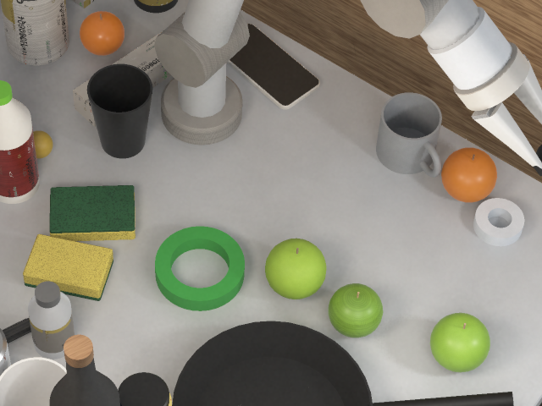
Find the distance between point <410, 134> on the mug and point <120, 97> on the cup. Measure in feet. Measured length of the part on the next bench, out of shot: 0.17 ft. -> approximately 1.3 ft
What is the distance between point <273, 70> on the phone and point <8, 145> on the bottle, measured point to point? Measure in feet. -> approximately 1.4 ft
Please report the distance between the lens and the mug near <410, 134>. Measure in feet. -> approximately 7.1 ft
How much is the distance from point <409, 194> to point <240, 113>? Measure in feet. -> approximately 0.8 ft
